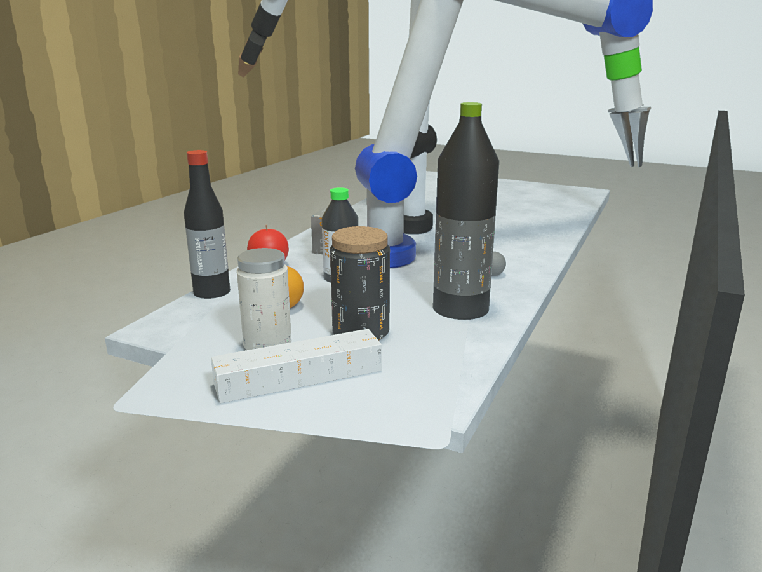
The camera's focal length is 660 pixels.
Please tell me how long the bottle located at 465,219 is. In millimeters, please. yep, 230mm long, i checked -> 230 mm
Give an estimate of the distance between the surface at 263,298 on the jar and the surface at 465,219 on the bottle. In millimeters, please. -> 222 mm
